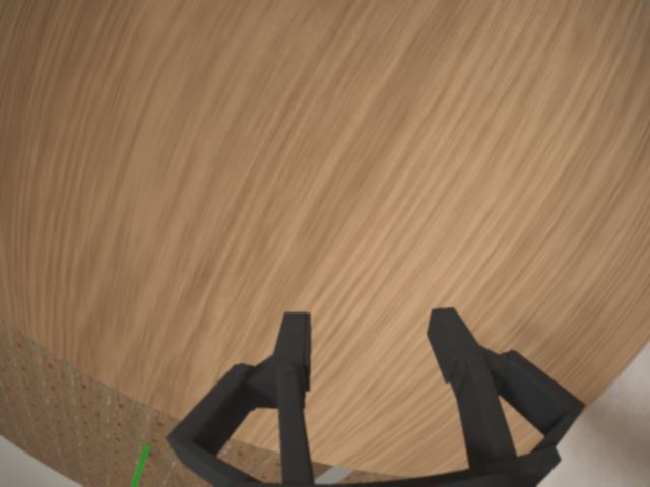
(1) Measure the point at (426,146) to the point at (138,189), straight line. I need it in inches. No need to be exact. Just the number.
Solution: 8
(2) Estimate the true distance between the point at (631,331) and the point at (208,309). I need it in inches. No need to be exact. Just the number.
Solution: 20
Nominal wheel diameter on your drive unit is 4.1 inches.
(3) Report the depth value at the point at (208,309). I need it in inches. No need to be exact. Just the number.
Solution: 10
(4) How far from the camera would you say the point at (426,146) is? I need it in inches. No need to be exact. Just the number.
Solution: 8
